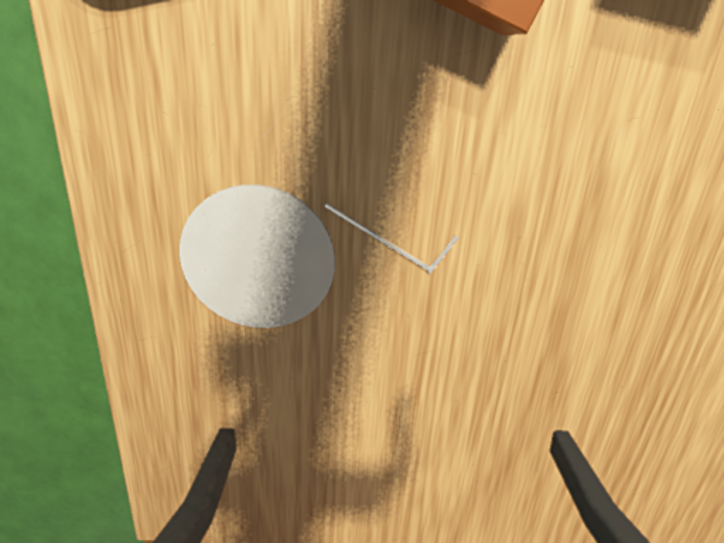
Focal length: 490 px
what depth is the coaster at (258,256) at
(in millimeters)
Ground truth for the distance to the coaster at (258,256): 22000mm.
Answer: Roughly 330mm. The 22000mm figure must have the wrong number or unit.
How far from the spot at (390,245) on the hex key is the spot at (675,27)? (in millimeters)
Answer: 202mm
